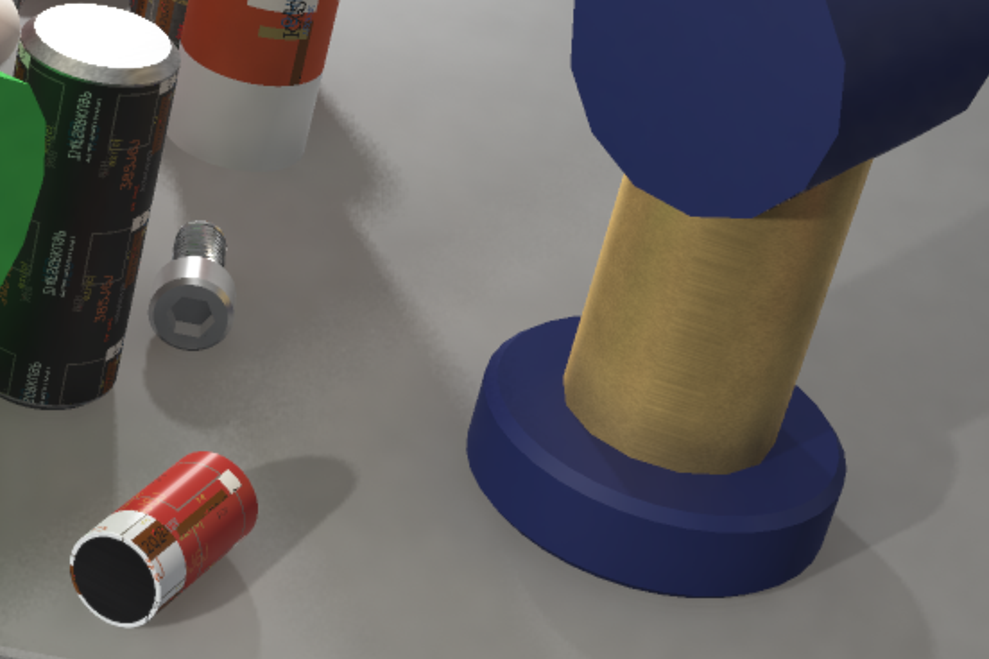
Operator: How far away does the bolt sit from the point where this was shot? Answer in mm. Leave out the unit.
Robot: 993
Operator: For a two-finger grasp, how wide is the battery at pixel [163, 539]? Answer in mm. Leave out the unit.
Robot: 32
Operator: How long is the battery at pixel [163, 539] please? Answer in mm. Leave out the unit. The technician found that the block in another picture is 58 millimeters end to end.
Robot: 67
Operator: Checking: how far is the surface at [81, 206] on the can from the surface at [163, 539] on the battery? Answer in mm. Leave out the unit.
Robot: 123
